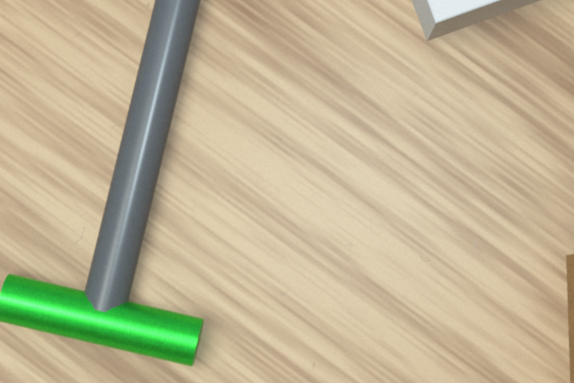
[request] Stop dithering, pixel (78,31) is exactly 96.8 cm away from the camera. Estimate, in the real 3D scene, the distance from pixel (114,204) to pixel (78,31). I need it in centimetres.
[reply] 11.7 cm
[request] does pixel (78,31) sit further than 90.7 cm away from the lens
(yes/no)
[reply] yes
